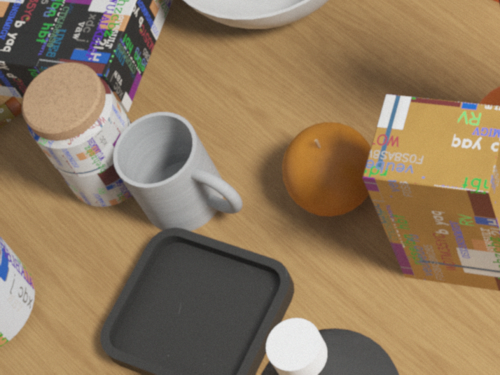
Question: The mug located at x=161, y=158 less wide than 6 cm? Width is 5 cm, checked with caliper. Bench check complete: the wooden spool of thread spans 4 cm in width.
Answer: yes

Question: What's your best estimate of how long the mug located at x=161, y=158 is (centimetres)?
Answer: 8

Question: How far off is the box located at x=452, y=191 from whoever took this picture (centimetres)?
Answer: 80

